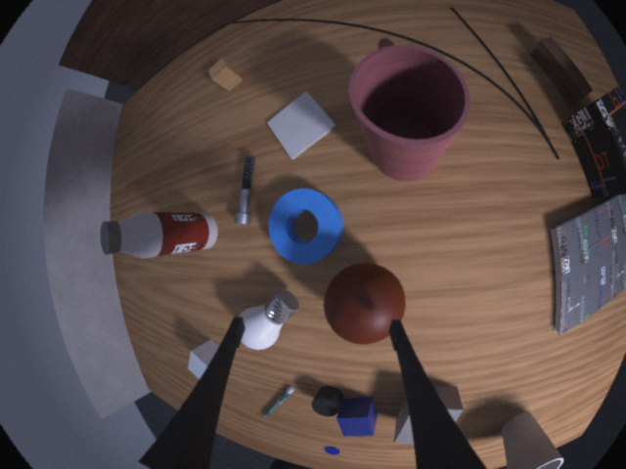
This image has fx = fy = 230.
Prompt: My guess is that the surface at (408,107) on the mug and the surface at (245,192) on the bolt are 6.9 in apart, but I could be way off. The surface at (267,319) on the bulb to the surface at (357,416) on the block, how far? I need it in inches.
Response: 5.6

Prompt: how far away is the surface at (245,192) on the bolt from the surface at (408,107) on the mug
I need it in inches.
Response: 7

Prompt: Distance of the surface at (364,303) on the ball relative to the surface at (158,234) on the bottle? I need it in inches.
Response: 7.5

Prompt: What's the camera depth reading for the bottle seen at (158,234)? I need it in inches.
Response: 7.2

